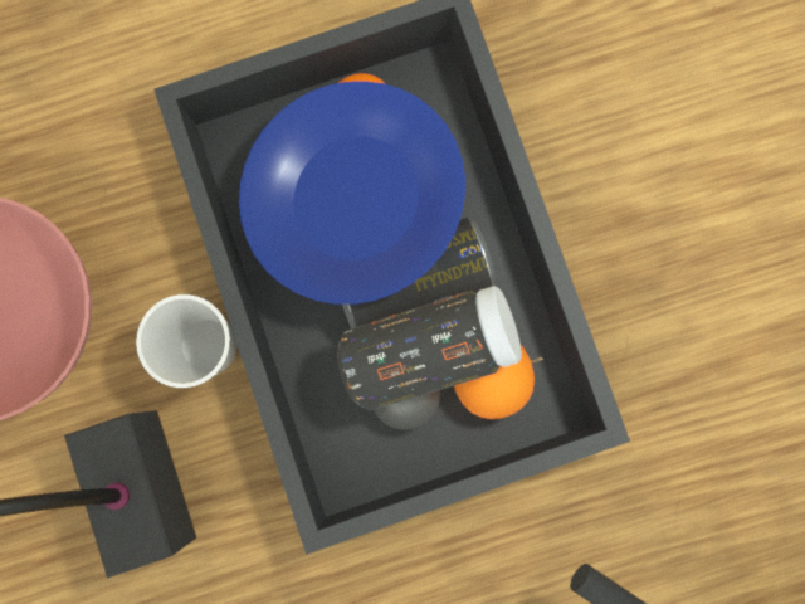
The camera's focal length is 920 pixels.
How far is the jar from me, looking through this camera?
65.4 centimeters
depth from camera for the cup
77.8 centimeters
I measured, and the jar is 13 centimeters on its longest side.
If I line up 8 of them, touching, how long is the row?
104 centimeters
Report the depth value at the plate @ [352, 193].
71.5 centimeters
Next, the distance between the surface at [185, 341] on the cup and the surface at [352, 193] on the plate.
19.1 centimeters
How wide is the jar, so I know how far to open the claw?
6 centimeters
